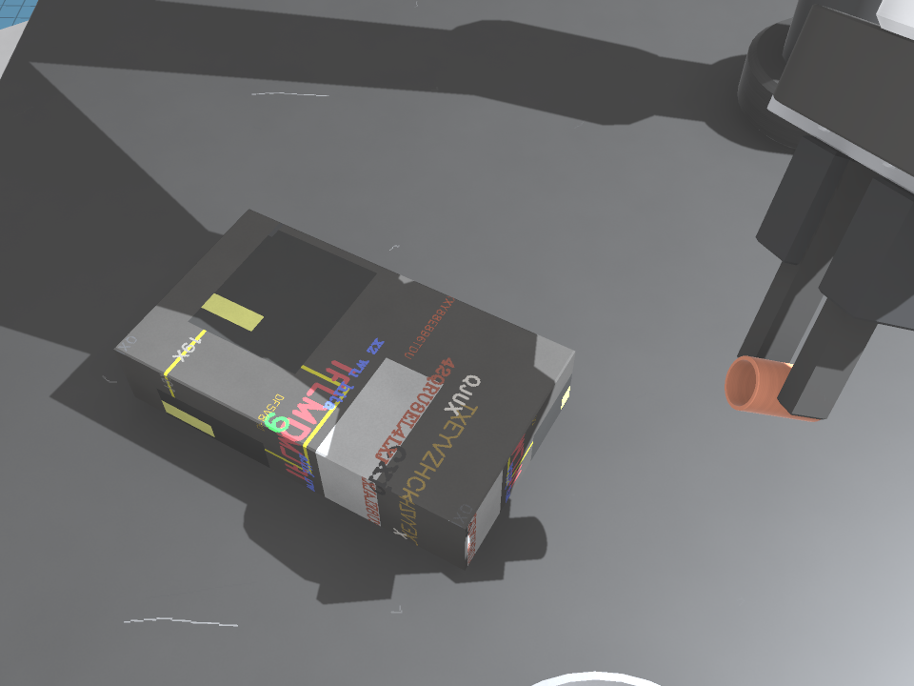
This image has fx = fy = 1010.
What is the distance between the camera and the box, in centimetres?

42.9 centimeters

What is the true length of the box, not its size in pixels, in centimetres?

17.9 centimeters

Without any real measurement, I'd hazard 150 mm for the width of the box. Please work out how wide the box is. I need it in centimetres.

10.4 centimeters

